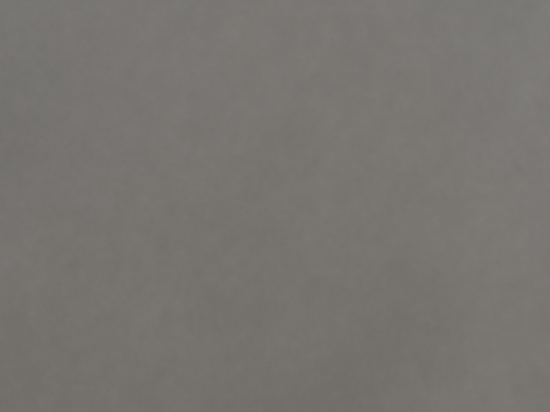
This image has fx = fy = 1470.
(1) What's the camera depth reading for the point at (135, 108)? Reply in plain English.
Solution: Roughly 45 centimeters.
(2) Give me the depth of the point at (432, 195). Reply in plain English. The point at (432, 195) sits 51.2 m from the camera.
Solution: Roughly 51.2 centimeters. The 51.2 m figure must have the wrong number or unit.
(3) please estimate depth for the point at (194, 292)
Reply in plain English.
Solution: It's about 46.7 centimeters away.
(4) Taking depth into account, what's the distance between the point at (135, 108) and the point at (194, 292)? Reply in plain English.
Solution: Just about 6.2 centimeters.
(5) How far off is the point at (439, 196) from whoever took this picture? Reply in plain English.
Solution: Somewhere near 51.3 centimeters.
